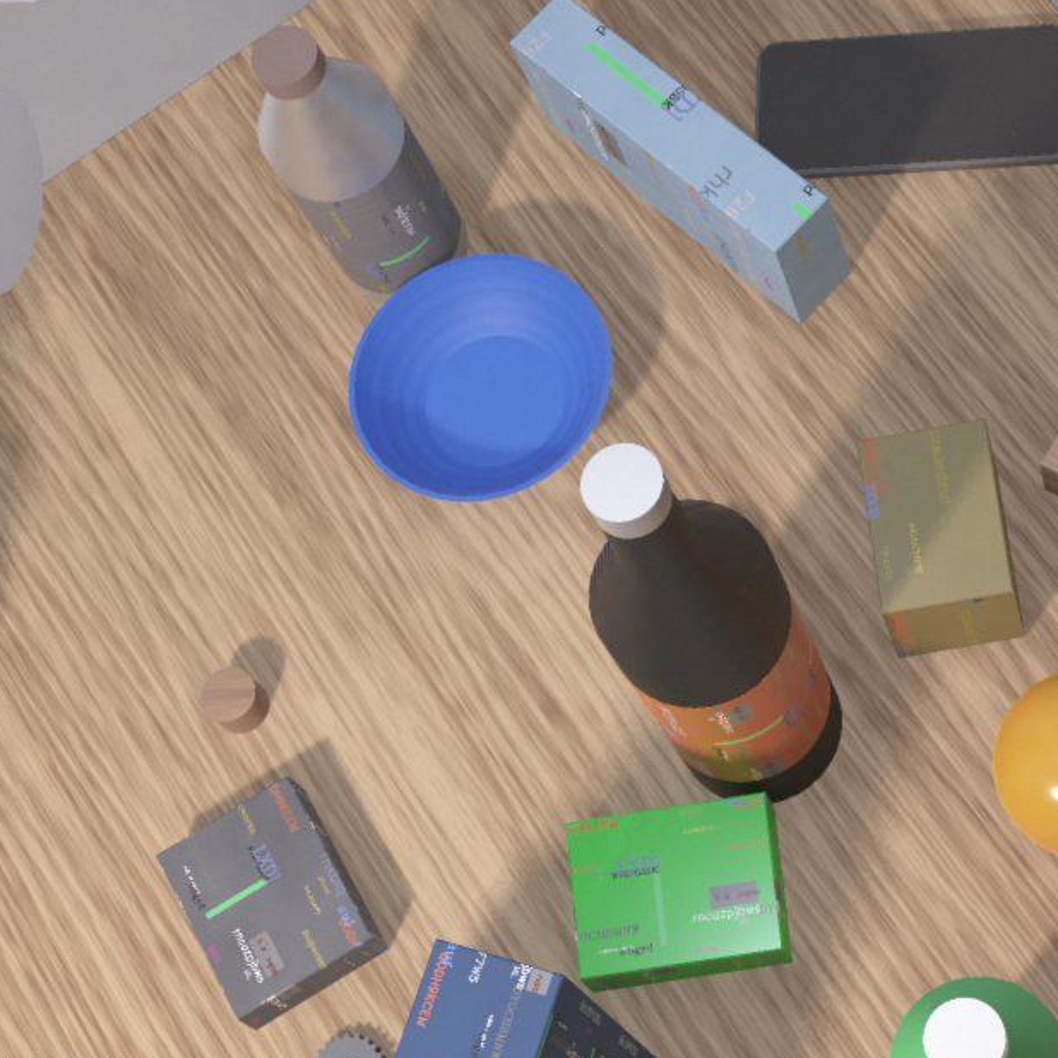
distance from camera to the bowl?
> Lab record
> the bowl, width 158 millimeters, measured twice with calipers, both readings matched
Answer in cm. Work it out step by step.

True span = 15.8 cm (from the question)
Opposite edges: (350, 377), (610, 377)
Apparent span = 610 - 350 = 260 px
Focal length ≈ 2800 px
Distance = focal length × true span / apparent span = 2800 × 15.8 / 260 = 170.2 cm
